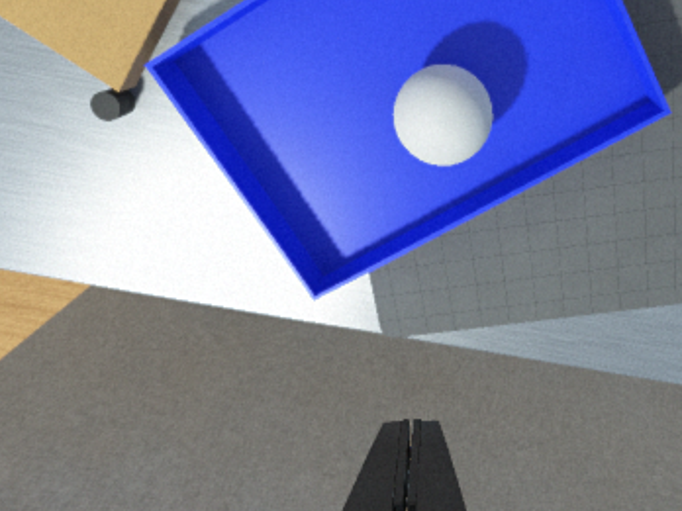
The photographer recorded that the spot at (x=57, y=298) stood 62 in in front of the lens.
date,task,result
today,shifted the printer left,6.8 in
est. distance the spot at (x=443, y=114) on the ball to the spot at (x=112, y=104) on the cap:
10 in.
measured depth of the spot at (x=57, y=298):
62 in.
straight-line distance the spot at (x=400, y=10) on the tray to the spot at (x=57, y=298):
50 in.
